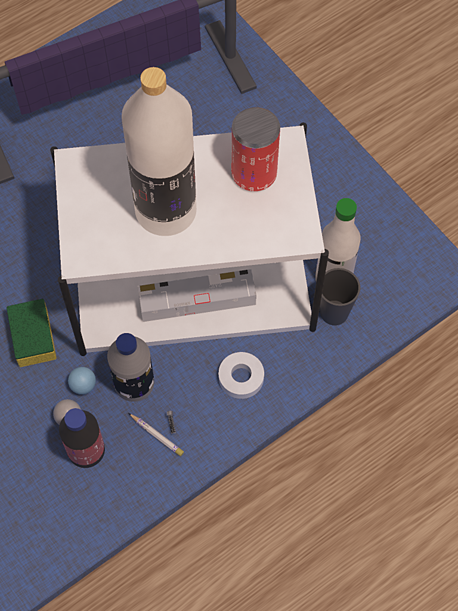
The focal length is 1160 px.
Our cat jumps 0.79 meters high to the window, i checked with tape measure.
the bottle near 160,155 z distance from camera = 1.45 meters
